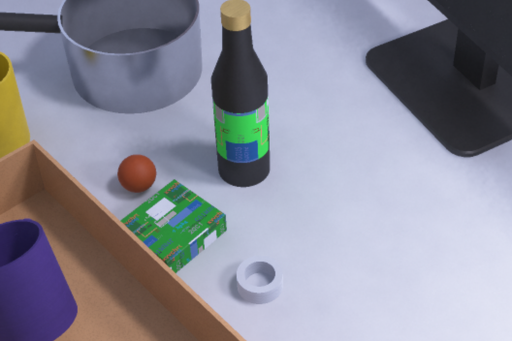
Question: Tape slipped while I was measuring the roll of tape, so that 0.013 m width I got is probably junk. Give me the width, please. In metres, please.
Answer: 0.046 m

